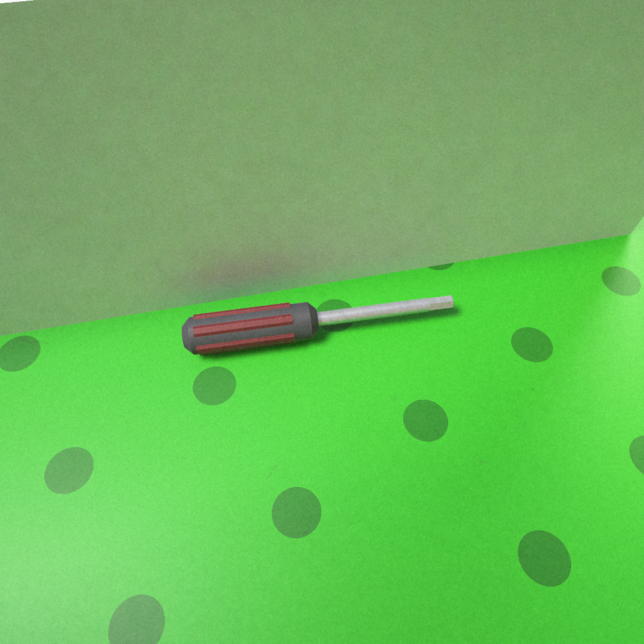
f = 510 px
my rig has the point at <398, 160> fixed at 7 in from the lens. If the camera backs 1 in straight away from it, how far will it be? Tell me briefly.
Going by the figure you gave, it's 8 in.

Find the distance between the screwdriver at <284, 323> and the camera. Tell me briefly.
That's 8 in.

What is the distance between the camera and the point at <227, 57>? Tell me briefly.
It's 5 in away.

